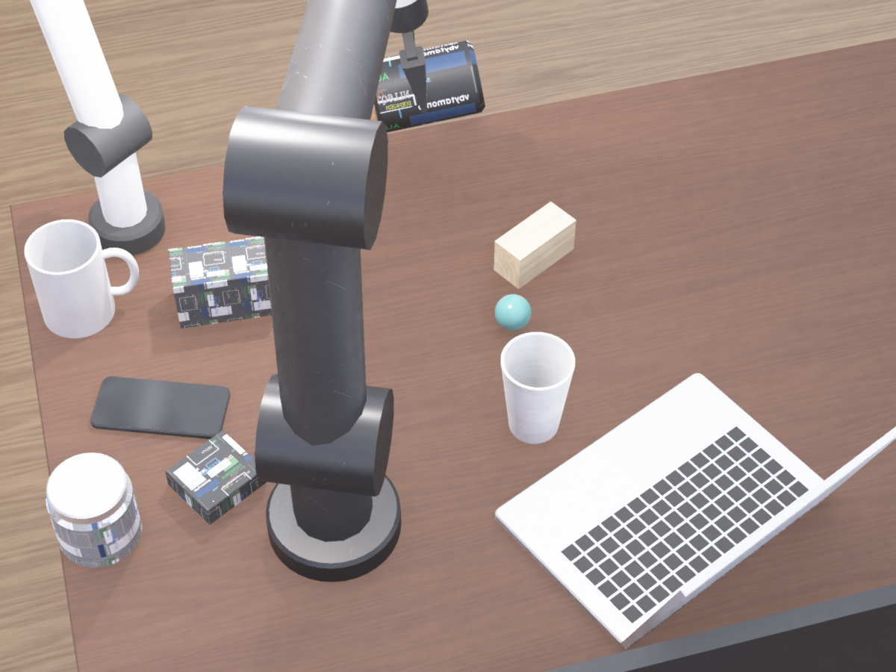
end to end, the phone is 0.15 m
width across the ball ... 0.04 m
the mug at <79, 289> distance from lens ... 1.88 m
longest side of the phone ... 0.15 m
